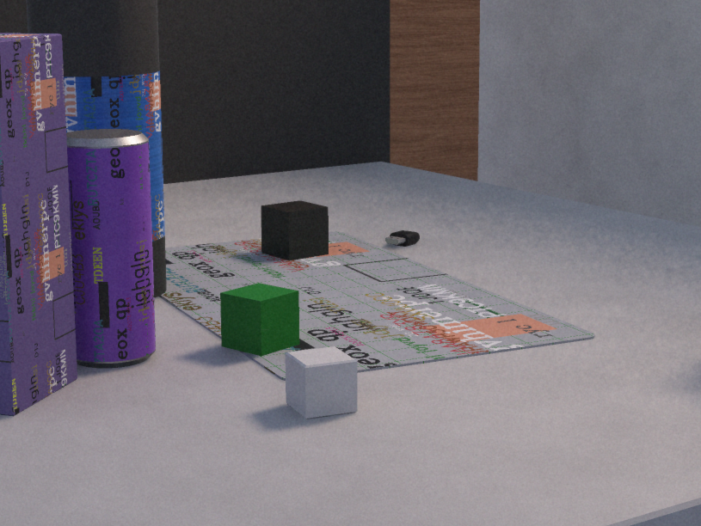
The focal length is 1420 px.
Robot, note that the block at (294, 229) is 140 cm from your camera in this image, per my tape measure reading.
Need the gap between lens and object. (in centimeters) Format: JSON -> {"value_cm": 140}
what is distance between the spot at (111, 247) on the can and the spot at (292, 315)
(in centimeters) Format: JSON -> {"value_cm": 15.4}
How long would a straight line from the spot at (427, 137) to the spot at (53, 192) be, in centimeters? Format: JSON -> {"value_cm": 345.6}
